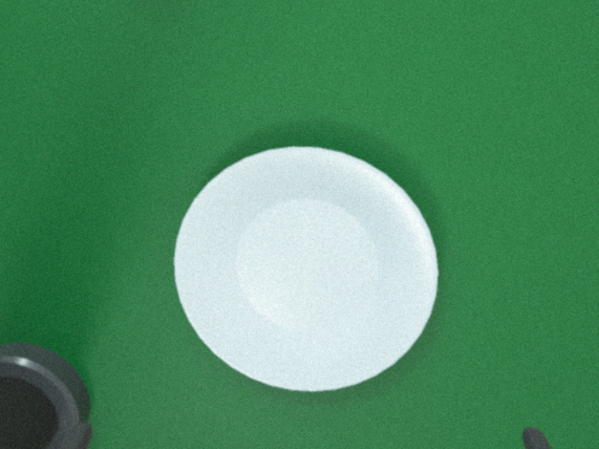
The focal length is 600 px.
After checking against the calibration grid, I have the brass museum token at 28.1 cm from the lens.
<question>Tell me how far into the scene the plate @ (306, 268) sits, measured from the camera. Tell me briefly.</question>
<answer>It's 38.1 cm away.</answer>
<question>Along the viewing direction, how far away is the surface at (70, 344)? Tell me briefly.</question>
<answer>It's roughly 42.4 cm from the lens.</answer>
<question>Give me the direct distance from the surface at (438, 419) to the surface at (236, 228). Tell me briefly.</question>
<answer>Looks like 19.1 cm.</answer>
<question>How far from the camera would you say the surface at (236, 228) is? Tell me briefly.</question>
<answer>Looks like 37.5 cm.</answer>
